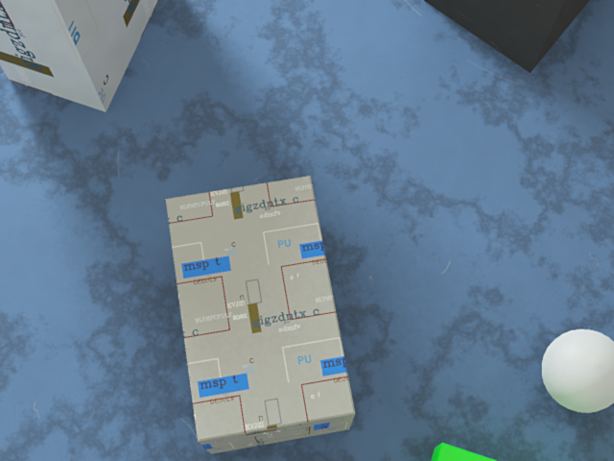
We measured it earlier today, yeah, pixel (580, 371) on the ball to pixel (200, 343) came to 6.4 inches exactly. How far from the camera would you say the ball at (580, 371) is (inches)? The scene depth at the ball at (580, 371) is 15.5 inches.
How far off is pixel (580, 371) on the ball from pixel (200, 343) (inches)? The vector from pixel (580, 371) on the ball to pixel (200, 343) has a length of 6.4 inches.
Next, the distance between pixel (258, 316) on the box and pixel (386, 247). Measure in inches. A straight line from pixel (258, 316) on the box to pixel (386, 247) would be 3.7 inches long.
